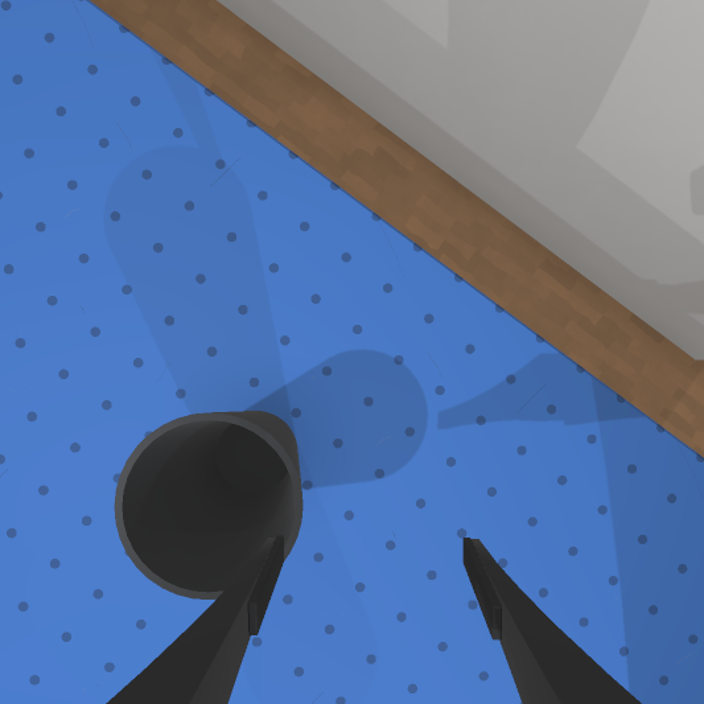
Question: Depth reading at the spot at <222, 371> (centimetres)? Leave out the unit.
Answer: 26.2

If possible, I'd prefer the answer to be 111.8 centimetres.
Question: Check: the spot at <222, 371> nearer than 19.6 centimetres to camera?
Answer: Nope.

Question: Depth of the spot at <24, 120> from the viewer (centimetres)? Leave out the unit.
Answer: 26

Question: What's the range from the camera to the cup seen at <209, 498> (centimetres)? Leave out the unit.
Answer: 23.1

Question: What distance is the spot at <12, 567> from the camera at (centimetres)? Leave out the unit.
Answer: 25.7

